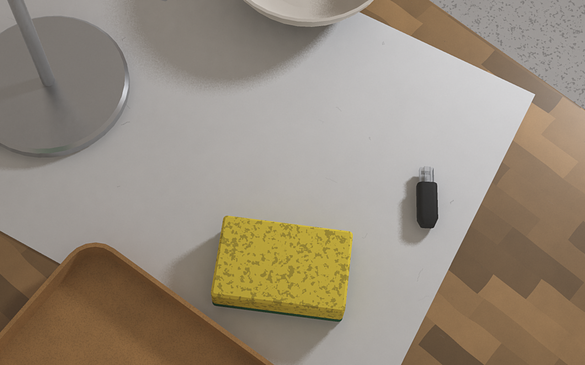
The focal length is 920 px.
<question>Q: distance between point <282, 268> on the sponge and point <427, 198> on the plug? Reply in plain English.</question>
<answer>Somewhere around 13.8 cm.</answer>
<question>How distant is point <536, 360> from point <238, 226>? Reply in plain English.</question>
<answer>The distance is about 25.8 cm.</answer>
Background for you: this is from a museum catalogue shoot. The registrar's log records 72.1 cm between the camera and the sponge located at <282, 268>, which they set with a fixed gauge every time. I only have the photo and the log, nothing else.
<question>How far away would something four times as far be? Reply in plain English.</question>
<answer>That would be 288.4 cm.</answer>
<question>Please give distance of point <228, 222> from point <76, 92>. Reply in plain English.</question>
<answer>Straight line: 18.4 cm.</answer>
